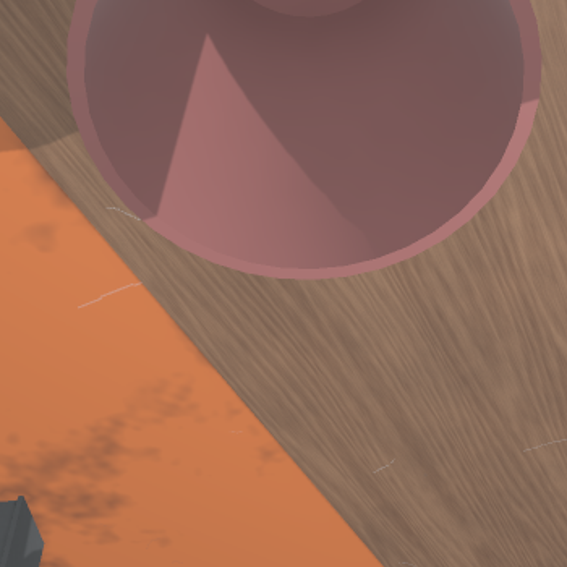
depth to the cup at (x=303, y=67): 22.4 cm.
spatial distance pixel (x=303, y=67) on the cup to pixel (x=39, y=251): 13 cm.
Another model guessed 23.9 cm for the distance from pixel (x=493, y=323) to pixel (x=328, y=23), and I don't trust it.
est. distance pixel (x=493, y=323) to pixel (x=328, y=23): 13.8 cm.
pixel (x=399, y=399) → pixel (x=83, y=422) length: 13.6 cm.
